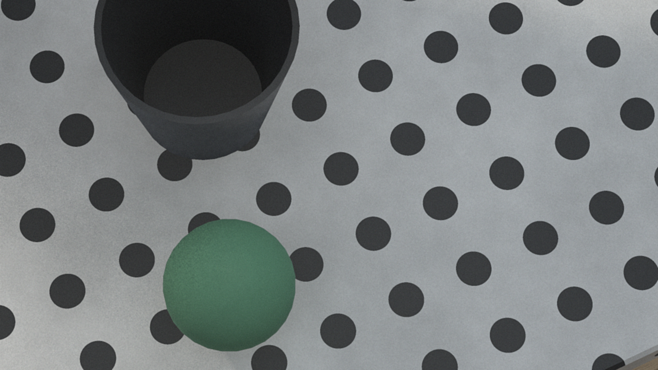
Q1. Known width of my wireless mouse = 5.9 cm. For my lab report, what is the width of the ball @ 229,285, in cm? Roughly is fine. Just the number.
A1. 6

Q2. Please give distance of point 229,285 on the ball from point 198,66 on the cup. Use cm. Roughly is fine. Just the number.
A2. 13

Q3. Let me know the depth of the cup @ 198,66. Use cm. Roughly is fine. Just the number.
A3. 95

